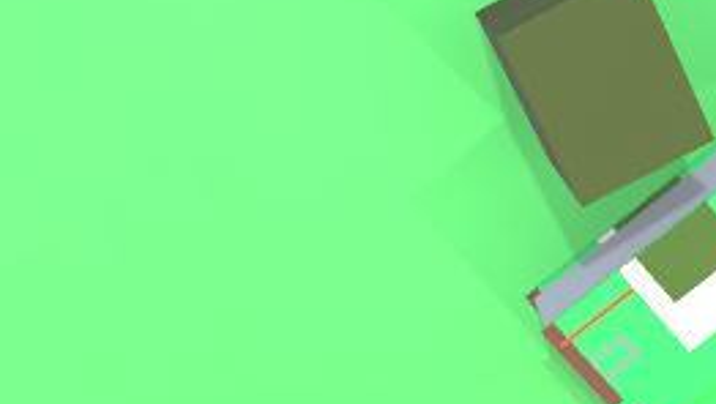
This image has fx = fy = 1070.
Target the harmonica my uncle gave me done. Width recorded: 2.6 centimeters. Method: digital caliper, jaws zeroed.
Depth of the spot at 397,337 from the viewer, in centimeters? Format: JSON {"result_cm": 32.1}
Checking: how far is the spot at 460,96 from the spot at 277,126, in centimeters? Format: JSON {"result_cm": 5.2}
